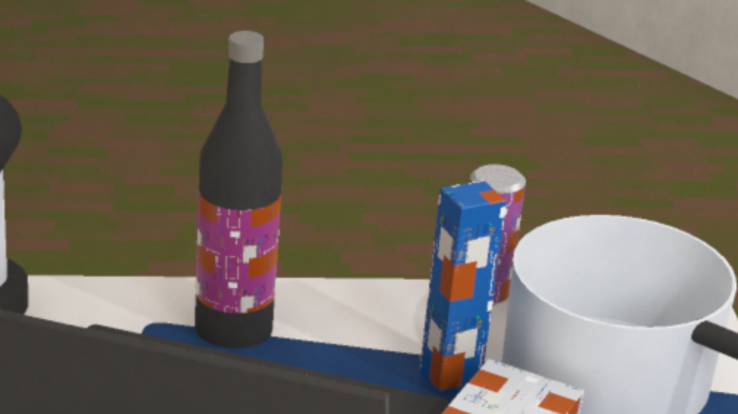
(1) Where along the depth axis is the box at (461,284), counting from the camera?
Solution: approx. 1.68 meters
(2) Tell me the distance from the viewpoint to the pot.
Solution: approx. 1.83 meters
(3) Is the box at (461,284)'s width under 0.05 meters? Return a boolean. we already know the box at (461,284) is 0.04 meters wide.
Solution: true
